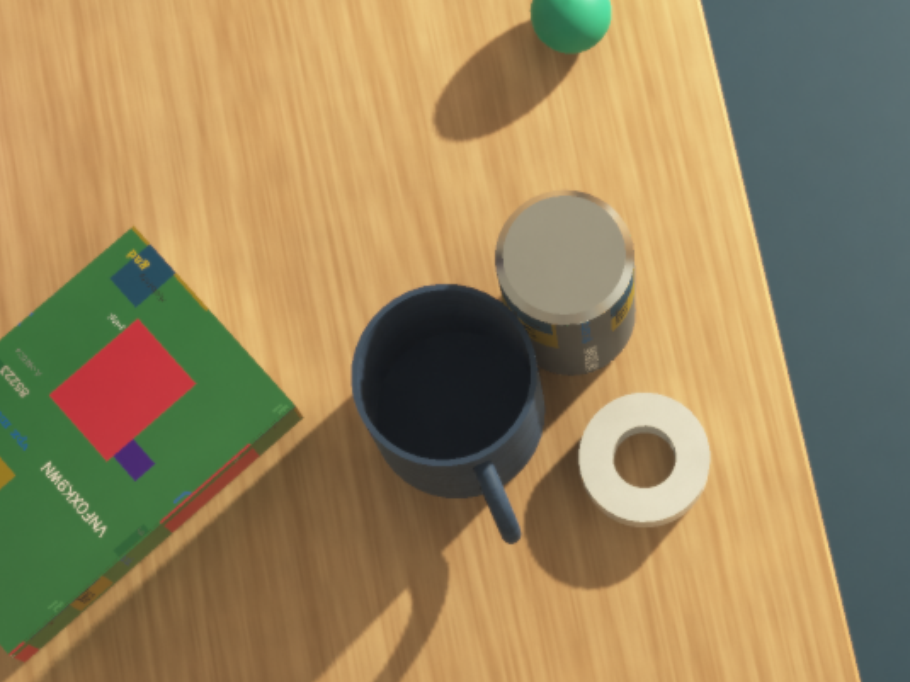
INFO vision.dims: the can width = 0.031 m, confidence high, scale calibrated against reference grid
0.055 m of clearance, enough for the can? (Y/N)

Y

